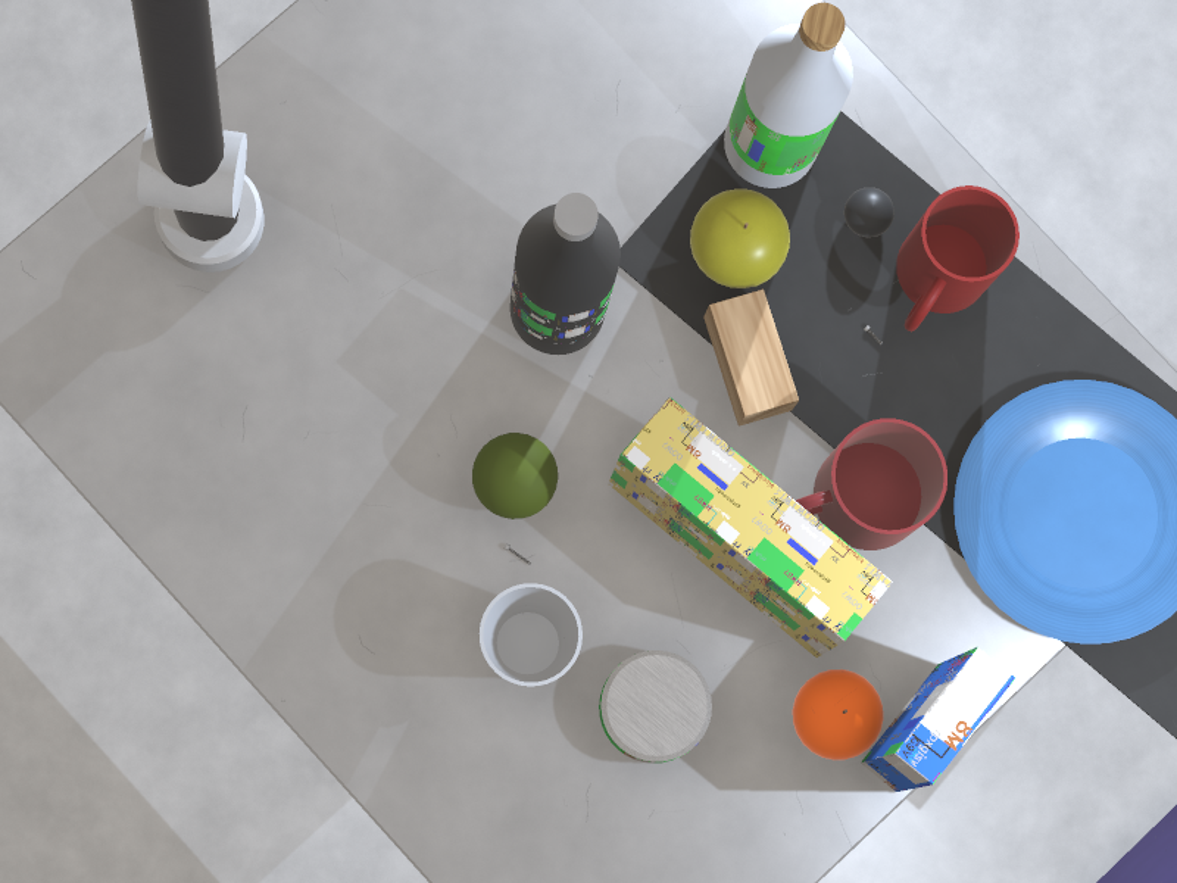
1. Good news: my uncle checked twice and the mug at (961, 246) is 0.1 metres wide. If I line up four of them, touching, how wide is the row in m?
0.4
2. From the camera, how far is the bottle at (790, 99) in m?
2.68
